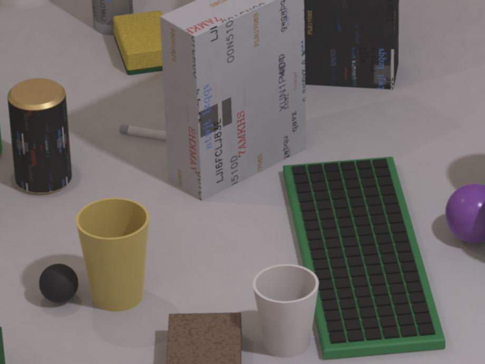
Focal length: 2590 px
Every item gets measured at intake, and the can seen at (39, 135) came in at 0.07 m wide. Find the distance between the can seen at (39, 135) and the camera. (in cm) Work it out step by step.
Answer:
Physical span ≈ 7.0 cm (your figure)
Edge pixels: (11, 138), (68, 133)
Apparent span = sqrt((68 - 11)^2 + (138 - 133)^2) = 57 px
Distance from the camera = focal length * physical span / apparent span = 2590 * 7.0 / 57 = 318.1 cm
